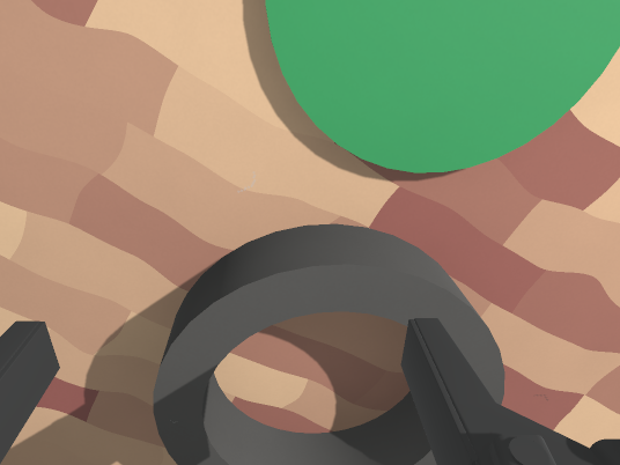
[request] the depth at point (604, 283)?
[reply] 144mm
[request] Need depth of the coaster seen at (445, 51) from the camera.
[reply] 104mm
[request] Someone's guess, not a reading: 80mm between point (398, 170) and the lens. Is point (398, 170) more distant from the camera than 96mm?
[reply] yes
